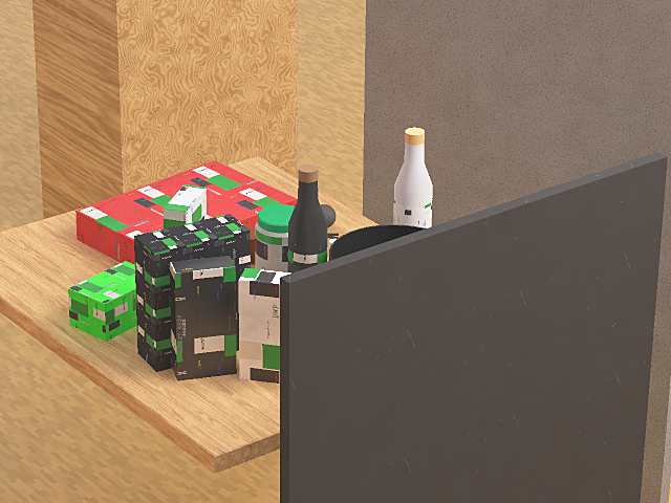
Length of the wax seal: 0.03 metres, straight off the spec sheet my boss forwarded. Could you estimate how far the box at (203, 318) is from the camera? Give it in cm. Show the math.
Actual size ≈ 18.0 cm
Opposite edges: (202, 259), (205, 377)
Size in the image = √((205 - 202)² + (377 - 259)²) = 118 px
Focal length ≈ 2330 px
Distance = focal length × actual size / size in the image = 2330 × 18.0 / 118 = 355.4 cm
